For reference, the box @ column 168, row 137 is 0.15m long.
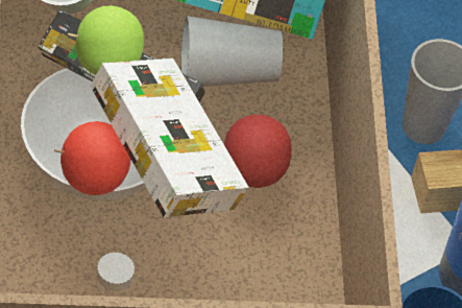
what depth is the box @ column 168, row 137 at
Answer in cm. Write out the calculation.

Actual span ~ 15.0 cm (given)
Opposite edges: (125, 61), (211, 211)
Span in pixels = sqrt((211 - 125)**2 + (211 - 61)**2) = 173 px
Focal length ~ 2530 px
Distance from the camera = focal length * actual span / span in pixels = 2530 * 15.0 / 173 = 219.4 cm
